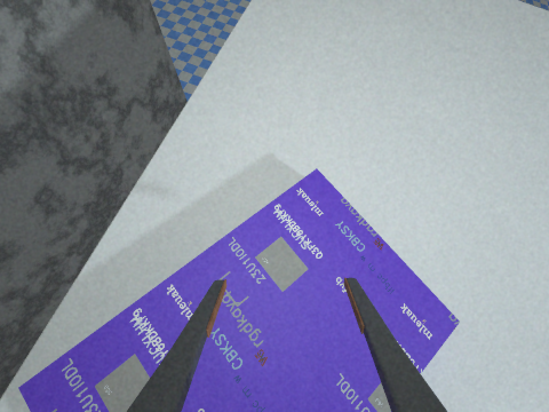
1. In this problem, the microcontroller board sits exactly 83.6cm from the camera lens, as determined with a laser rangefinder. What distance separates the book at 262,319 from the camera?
That's 18.1cm.
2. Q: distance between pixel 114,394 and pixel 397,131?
Around 32.6cm, point to point.
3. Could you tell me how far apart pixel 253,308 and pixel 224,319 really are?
approx 2.1cm
